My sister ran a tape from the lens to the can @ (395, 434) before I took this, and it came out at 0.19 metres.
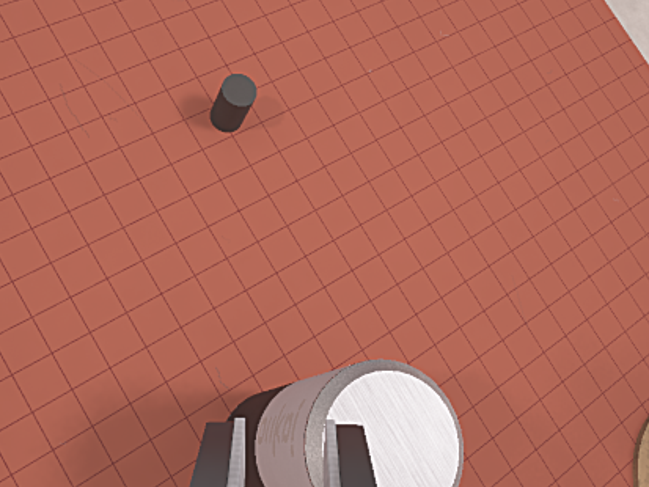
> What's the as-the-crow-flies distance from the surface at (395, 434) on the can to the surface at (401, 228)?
Straight line: 0.167 metres.
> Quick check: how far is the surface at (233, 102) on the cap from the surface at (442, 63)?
0.136 metres
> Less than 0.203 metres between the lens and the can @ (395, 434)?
Yes
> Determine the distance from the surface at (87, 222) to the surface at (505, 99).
I get 0.232 metres.
